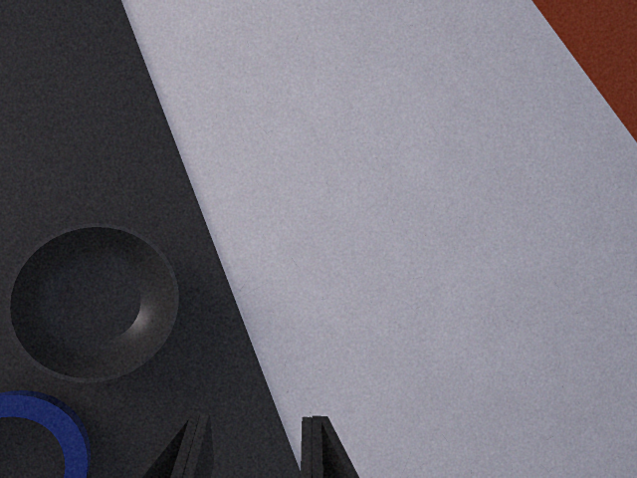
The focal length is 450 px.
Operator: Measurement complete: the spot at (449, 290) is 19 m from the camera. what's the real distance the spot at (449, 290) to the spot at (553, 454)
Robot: 8.3 inches
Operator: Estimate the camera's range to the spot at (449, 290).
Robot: It looks closer to 18.9 inches, so I'd double-check that 19 m.
